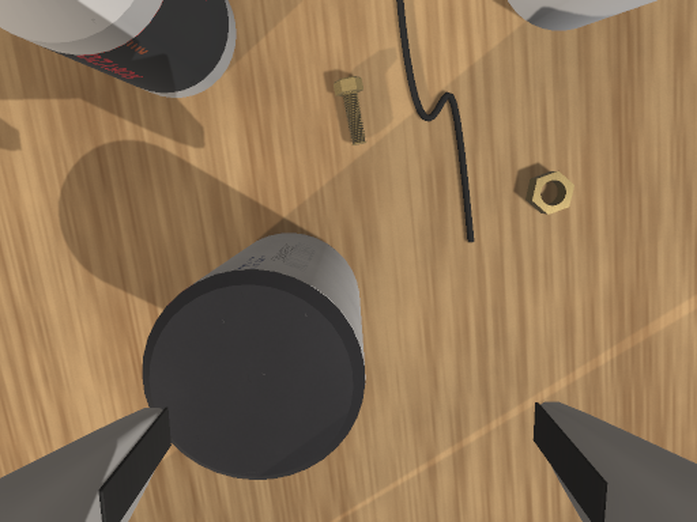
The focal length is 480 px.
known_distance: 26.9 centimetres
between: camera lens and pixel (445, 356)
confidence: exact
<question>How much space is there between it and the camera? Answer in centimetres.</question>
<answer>26.9</answer>
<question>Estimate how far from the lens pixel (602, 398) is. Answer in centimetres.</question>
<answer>27.3</answer>
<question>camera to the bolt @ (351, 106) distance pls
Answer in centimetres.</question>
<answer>23.7</answer>
